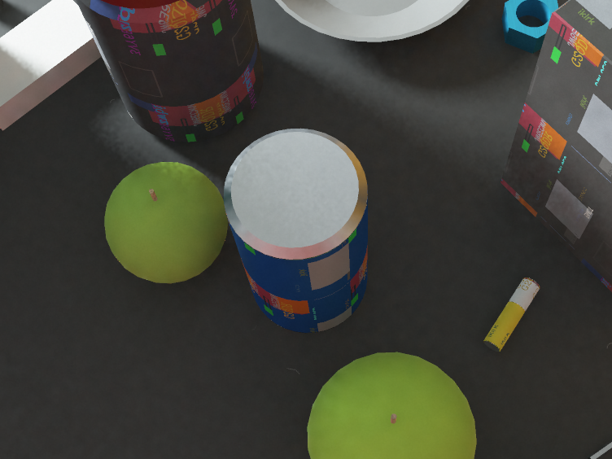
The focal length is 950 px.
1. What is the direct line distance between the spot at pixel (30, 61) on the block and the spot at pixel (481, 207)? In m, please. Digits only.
0.288
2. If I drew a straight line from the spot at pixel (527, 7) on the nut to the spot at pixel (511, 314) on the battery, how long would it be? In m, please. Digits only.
0.204
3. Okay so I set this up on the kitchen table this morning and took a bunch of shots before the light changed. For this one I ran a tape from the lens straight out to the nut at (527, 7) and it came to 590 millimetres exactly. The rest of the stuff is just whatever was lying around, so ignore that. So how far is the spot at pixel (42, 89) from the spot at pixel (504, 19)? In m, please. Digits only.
0.289
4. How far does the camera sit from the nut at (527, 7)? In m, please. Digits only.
0.59
